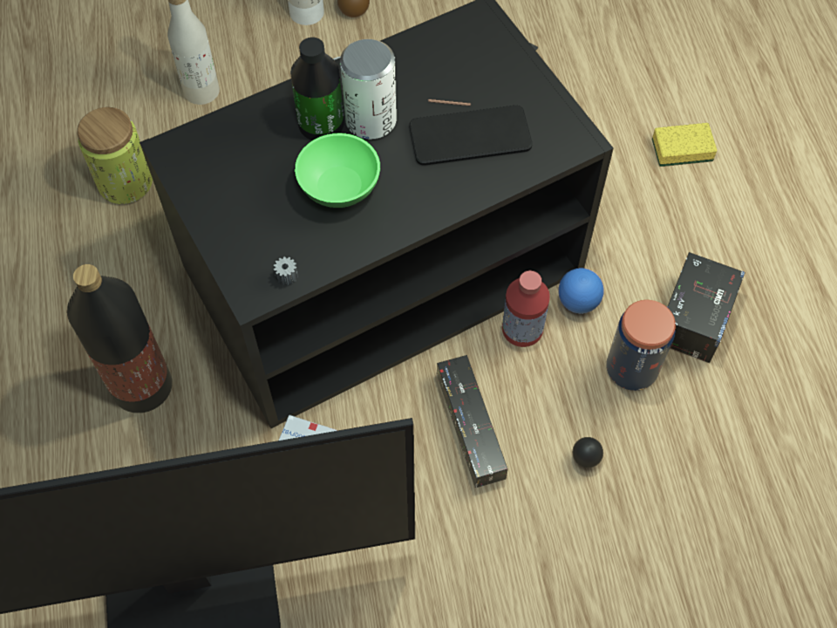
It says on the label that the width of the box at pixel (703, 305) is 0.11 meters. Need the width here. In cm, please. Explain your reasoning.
Physical size = 11.0 cm (given)
There's nothing to calculate: the width is 11.0 cm.
